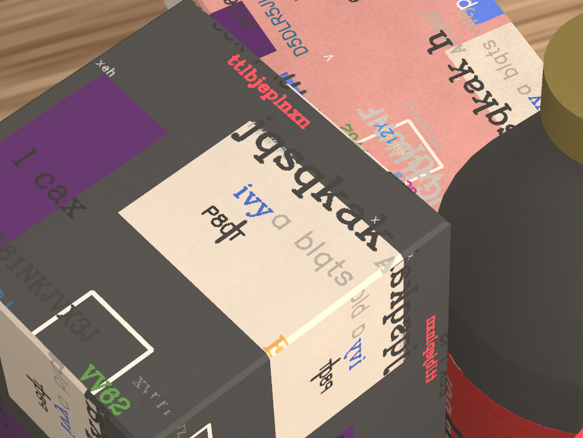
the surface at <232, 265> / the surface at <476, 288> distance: 3.5 in
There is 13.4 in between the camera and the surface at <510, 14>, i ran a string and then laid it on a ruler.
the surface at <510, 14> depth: 13.4 in
